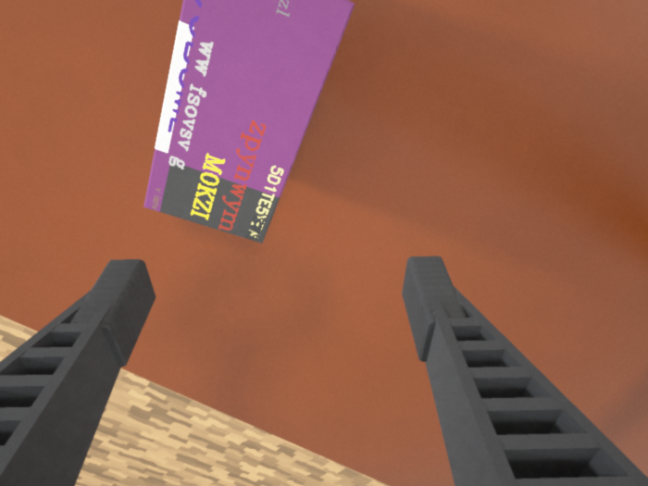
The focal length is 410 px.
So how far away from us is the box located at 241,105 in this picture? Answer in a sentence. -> The depth of the box located at 241,105 is 17.7 cm.
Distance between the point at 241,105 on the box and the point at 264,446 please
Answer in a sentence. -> Going straight from the point at 241,105 on the box to the point at 264,446 covers 228.3 cm.
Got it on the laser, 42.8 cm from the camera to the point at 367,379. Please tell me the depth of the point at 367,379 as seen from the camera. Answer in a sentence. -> The z-distance from the camera to the point at 367,379 is 42.8 cm.
